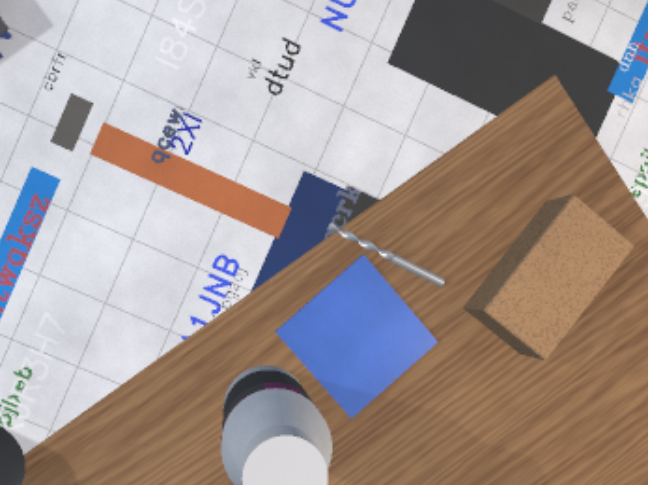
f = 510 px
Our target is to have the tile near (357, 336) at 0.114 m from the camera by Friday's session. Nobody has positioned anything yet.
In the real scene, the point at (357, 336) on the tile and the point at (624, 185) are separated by 0.173 m, point to point.
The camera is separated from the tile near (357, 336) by 0.28 m.
